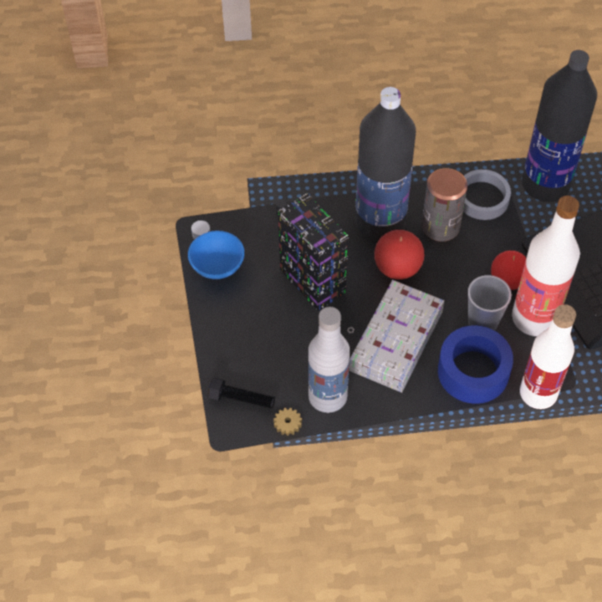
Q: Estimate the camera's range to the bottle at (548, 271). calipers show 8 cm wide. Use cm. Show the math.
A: Real span ≈ 8.0 cm, as given
Endpoints: (526, 257), (572, 273)
Apparent span = sqrt((572 - 526)^2 + (273 - 257)^2) = 49 px
Focal length ≈ 1170 px
Depth = focal length * real span / apparent span = 1170 * 8.0 / 49 = 191.0 cm
